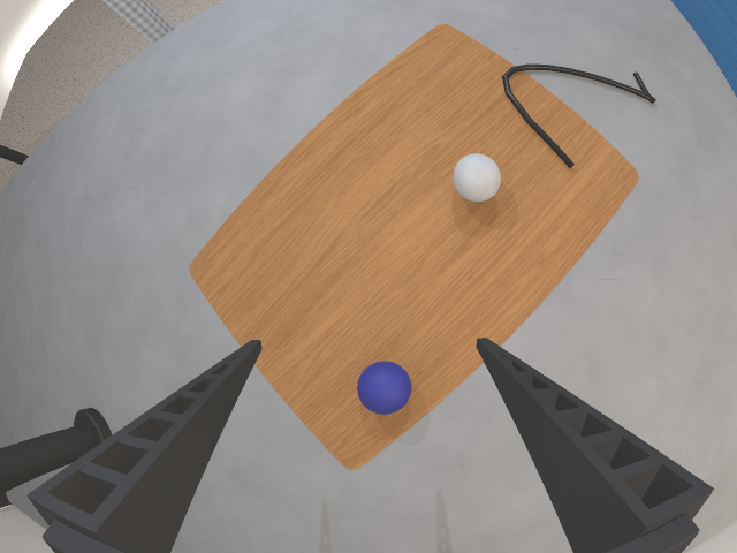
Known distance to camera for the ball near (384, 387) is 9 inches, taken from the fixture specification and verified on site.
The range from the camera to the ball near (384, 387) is 9 inches.
